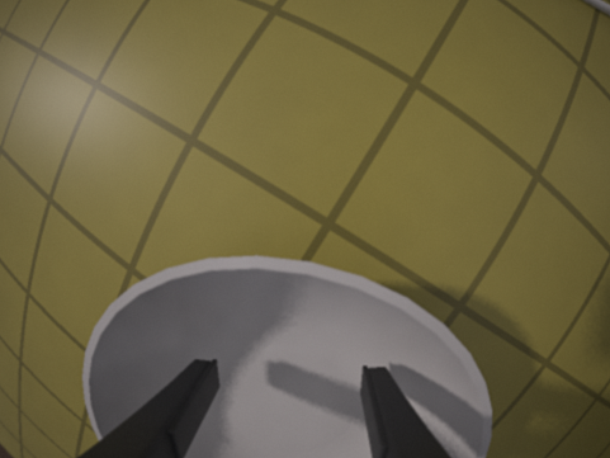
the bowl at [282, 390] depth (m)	0.12
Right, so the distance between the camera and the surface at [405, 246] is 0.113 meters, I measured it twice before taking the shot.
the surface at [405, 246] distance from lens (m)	0.113
